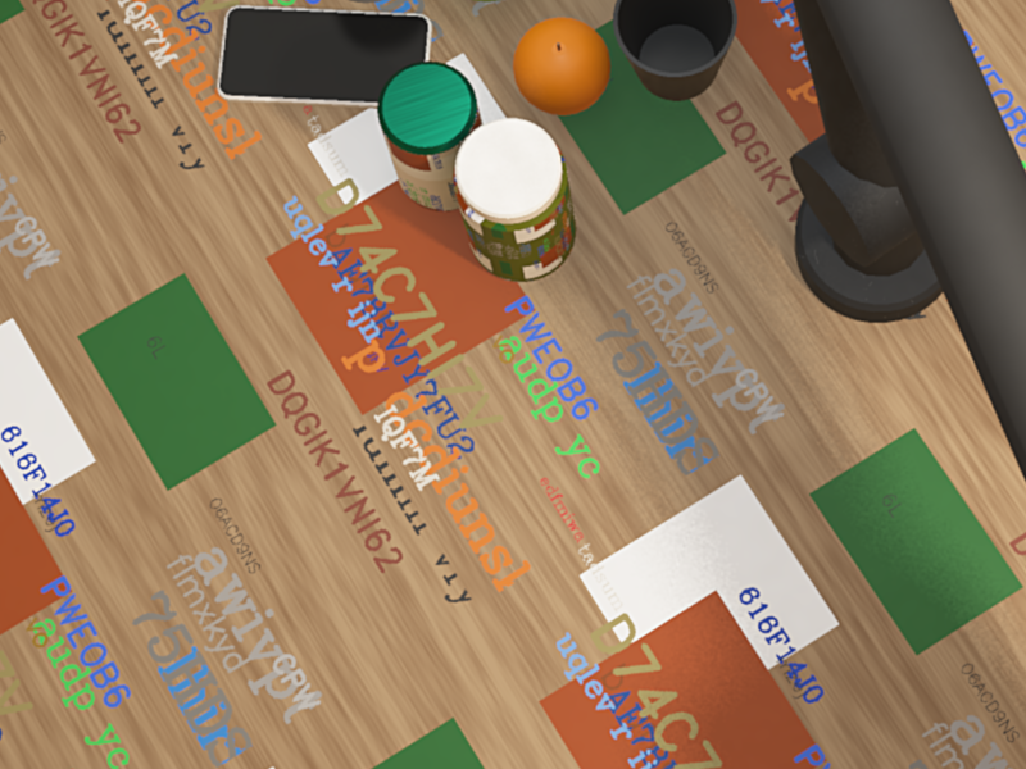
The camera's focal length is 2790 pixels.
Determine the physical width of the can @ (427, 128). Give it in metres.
0.06
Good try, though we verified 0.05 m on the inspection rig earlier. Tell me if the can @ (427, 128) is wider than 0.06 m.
no
